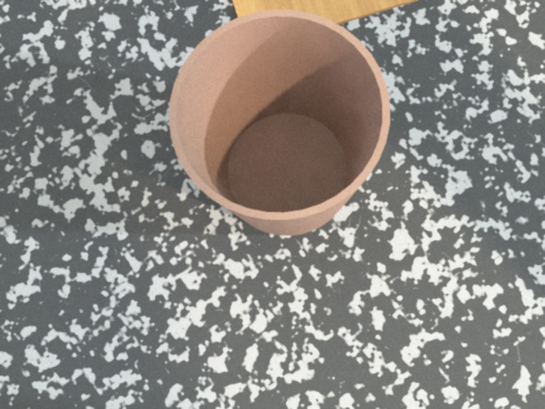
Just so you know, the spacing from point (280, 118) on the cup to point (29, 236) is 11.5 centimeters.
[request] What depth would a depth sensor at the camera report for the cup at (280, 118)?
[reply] around 46.9 centimeters
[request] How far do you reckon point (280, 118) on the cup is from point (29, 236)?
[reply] 11.5 centimeters
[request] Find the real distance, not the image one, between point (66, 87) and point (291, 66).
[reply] around 10.7 centimeters
